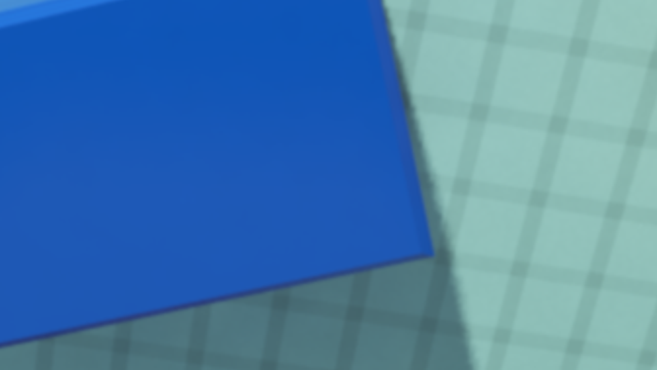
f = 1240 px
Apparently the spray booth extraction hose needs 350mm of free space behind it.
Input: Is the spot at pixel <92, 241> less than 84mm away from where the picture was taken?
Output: nope
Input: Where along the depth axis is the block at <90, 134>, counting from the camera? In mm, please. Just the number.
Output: 128
